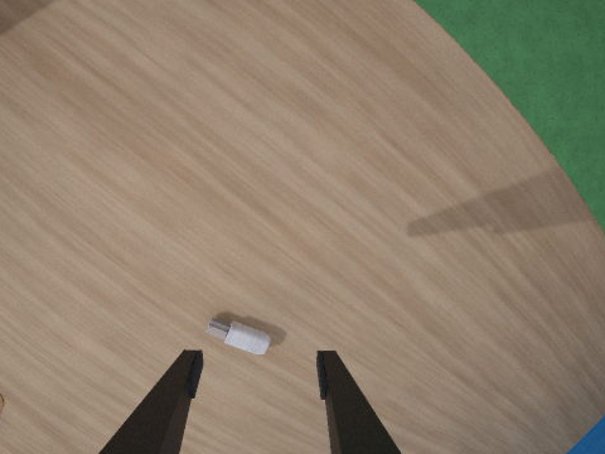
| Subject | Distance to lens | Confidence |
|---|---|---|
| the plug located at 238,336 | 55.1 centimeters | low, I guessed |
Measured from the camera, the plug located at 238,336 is 28.4 centimeters away.
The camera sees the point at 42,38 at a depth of 22.4 centimeters.
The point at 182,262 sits 27.8 centimeters from the camera.
